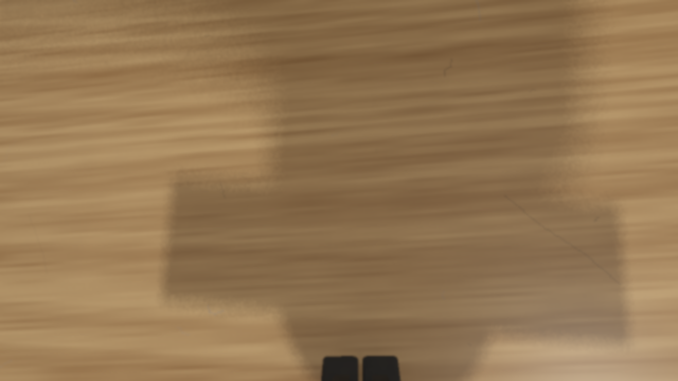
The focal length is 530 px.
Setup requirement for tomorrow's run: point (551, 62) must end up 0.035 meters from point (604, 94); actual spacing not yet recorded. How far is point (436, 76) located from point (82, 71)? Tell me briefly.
I get 0.115 meters.
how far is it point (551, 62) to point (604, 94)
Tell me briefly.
Somewhere around 0.017 meters.
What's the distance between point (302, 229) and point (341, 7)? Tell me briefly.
About 0.072 meters, straight-line.
